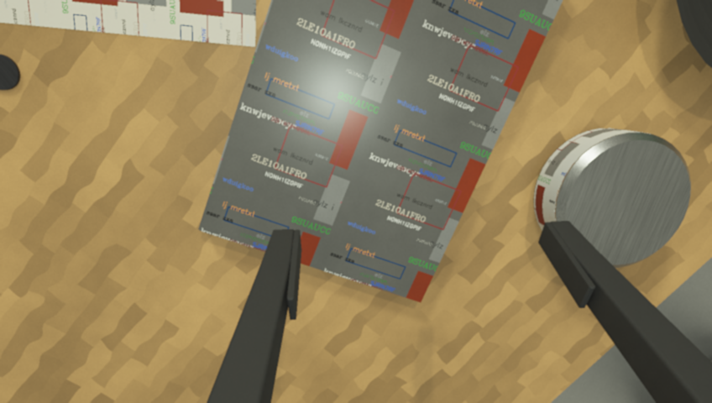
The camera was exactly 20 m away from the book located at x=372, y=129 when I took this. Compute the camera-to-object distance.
Roughly 0.241 m. The 20 m figure must have the wrong number or unit.

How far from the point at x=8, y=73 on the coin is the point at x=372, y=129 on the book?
roughly 0.205 m

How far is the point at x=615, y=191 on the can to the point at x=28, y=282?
roughly 0.366 m

